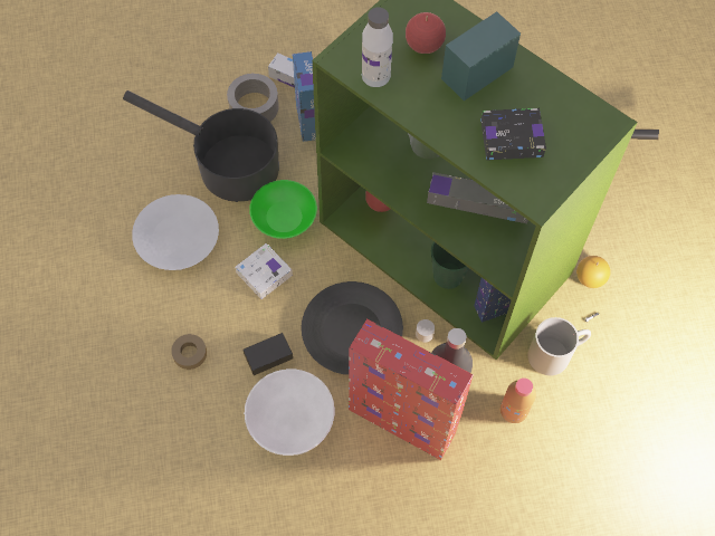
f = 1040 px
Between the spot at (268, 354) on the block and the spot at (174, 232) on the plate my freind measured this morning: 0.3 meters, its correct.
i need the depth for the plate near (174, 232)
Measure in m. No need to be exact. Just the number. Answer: 1.9
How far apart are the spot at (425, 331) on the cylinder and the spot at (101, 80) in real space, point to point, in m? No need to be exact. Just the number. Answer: 0.8
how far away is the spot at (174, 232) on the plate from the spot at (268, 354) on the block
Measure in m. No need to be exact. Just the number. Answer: 0.3
